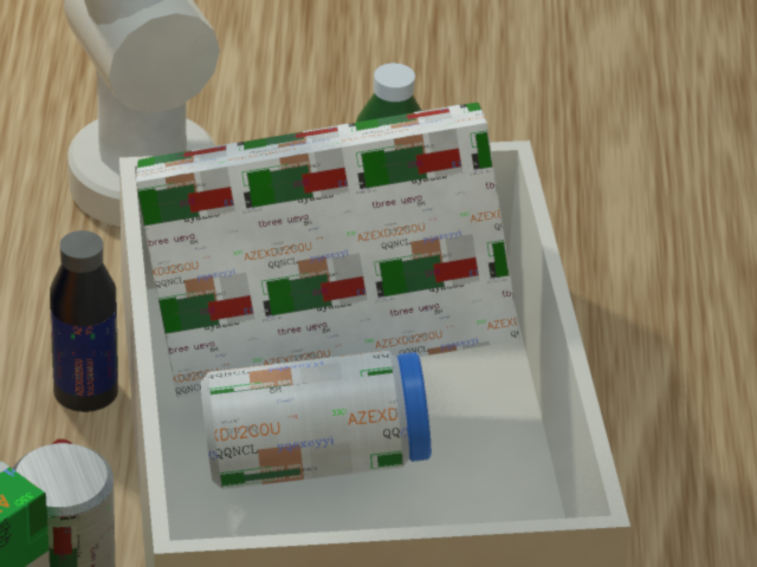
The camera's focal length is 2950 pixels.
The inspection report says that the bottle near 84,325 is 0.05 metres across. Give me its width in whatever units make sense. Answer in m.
0.05 metres

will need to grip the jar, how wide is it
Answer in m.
Roughly 0.09 metres

